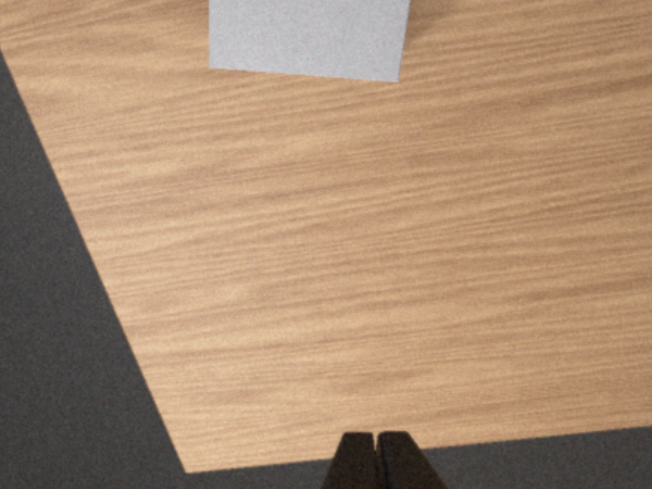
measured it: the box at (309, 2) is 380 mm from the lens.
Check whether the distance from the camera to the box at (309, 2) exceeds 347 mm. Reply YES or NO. YES
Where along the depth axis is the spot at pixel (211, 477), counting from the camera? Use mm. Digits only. 2414
